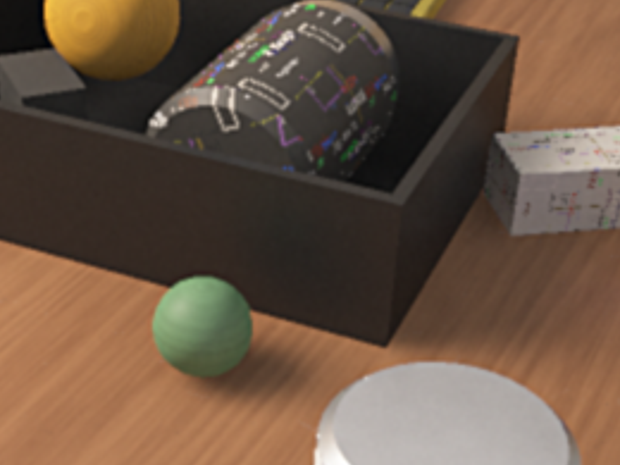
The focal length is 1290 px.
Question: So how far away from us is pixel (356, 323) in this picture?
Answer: About 57.7 cm

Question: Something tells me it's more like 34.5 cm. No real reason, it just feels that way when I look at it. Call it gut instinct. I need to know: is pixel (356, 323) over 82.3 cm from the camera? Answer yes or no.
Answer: No

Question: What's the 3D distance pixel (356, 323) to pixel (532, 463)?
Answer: About 23 cm

